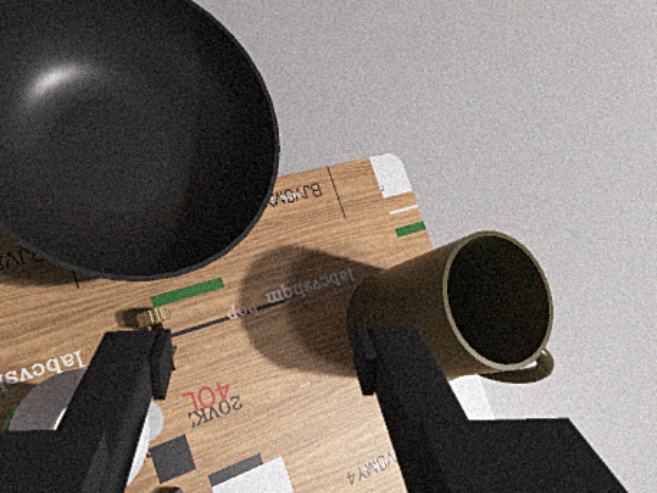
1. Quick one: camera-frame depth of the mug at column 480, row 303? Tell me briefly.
Around 42.9cm.
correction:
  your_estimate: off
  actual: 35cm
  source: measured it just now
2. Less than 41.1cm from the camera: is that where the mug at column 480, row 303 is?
yes
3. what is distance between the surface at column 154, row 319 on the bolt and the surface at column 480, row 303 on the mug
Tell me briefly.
I get 17.4cm.
